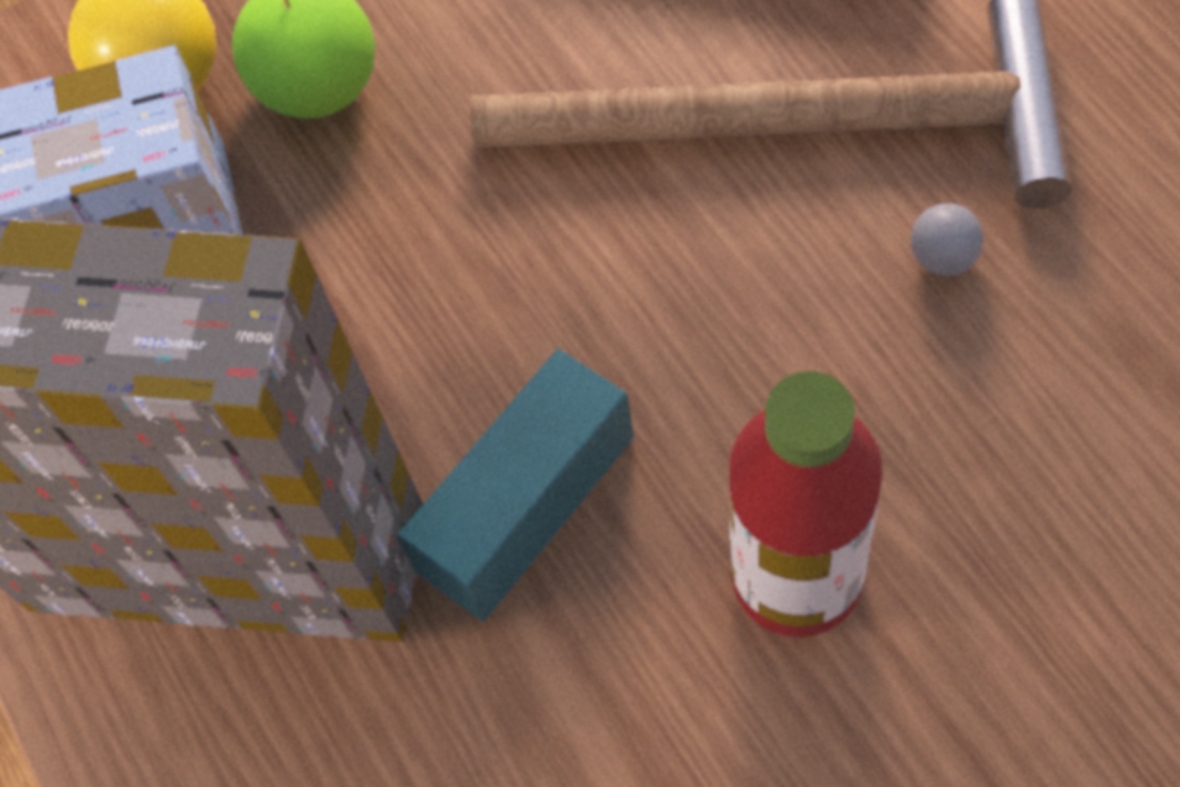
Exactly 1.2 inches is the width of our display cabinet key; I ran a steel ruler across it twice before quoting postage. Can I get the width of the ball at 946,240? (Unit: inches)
1.3 inches.
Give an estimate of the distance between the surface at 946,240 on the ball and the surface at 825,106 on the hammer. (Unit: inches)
3.7 inches.
